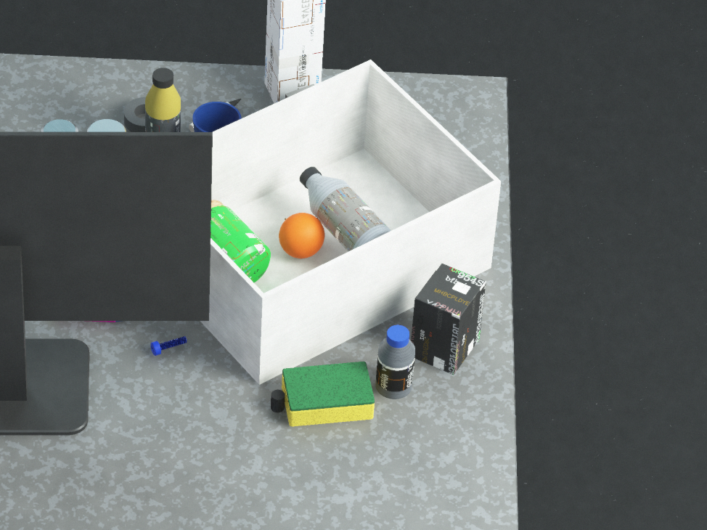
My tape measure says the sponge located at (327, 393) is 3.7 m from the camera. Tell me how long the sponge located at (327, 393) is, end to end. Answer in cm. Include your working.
Depth ≈ 370.0 cm, as given
Opposite edges: (285, 397), (371, 389)
Span in pixels = √((371 − 285)² + (397 − 389)²) = 86 px
Focal length ≈ 2980 px
Actual span = depth × span in pixels / focal length = 370.0 × 86 / 2980 = 10.7 cm
